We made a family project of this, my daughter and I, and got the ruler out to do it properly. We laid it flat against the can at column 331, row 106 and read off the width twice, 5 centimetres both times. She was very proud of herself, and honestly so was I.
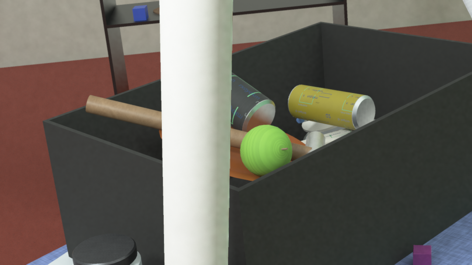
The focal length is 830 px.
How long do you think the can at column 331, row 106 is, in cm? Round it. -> It's 13 centimetres long.
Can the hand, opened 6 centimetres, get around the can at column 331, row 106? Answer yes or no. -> Yes
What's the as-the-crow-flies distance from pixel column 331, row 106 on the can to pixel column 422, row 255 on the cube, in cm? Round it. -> I get 25 centimetres.
